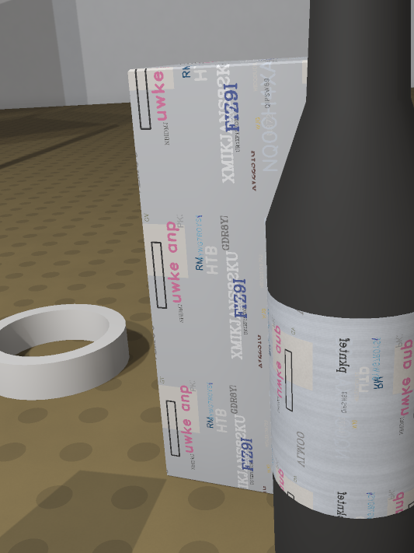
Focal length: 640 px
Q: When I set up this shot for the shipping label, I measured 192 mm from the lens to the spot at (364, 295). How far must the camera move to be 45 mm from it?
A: 147 mm
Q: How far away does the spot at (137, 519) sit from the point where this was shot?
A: 285 mm
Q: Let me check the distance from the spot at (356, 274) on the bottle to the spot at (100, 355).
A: 243 mm
